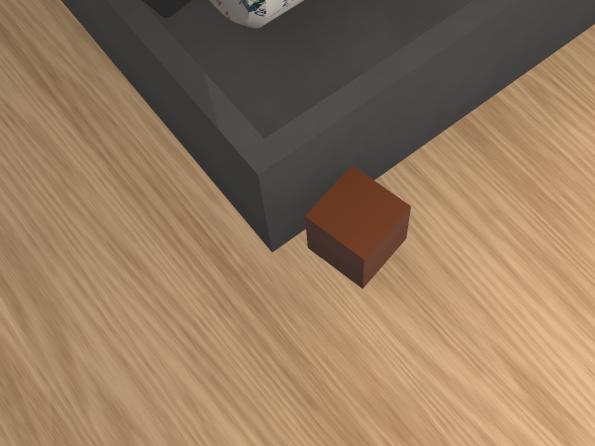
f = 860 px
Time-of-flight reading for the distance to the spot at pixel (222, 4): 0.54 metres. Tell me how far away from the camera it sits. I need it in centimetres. 54cm
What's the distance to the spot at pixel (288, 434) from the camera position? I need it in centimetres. 44.2cm
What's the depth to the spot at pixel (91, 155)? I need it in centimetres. 52.3cm
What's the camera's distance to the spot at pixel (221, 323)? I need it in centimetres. 47.1cm
